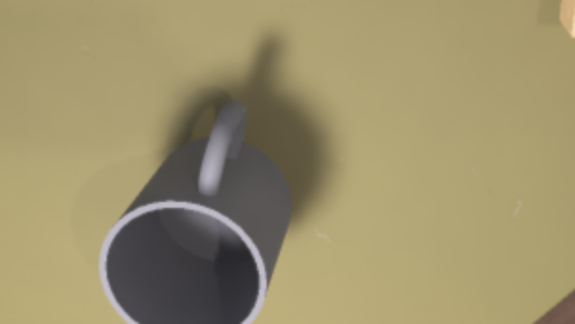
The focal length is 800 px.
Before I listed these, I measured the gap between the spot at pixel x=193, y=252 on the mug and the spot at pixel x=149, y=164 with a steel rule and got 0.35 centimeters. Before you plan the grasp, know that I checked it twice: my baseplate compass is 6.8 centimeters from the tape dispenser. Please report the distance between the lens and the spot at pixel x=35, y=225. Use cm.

47.7 centimeters

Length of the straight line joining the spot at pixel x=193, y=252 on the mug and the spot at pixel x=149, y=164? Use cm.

I think there's been a mix-up: it looks like 5.6 centimeters, not 0.35 centimeters.

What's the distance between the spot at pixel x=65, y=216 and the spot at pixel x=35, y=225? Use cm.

2 centimeters

